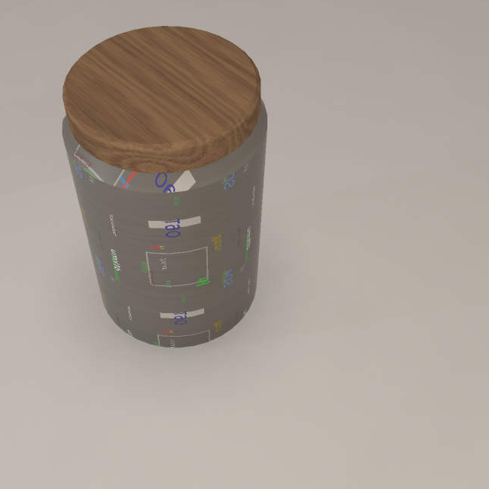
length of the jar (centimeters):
15.4
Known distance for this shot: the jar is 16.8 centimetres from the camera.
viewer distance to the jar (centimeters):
16.8
